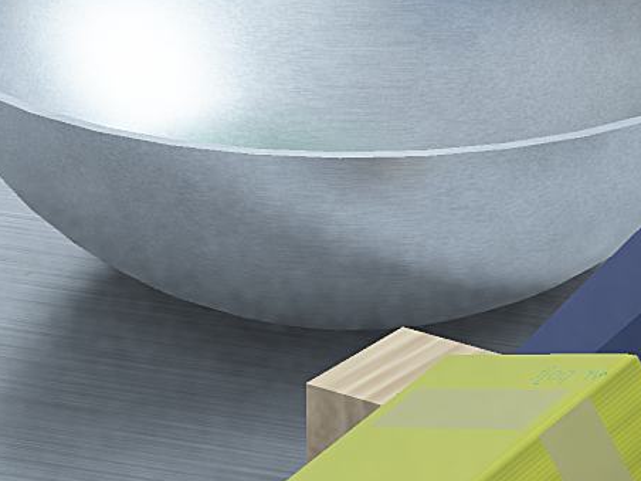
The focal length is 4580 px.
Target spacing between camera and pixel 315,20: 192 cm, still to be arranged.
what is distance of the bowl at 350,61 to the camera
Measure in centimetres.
105.1 cm
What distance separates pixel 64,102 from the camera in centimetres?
101.6 cm
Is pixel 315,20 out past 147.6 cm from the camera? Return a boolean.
false
